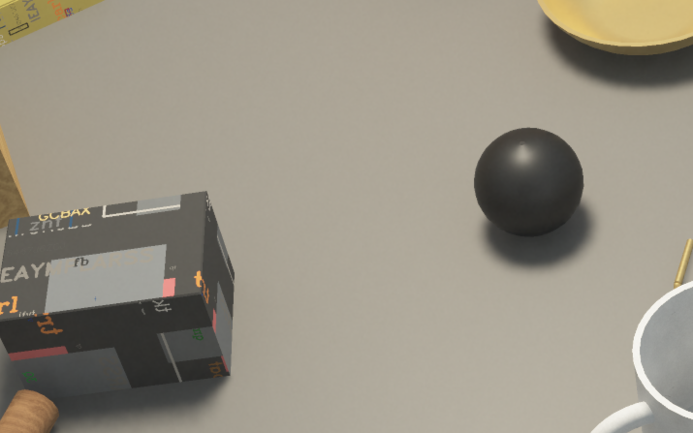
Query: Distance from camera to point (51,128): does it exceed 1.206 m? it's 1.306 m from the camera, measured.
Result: yes
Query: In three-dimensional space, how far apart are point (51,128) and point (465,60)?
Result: ~0.29 m
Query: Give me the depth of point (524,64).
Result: ~1.26 m
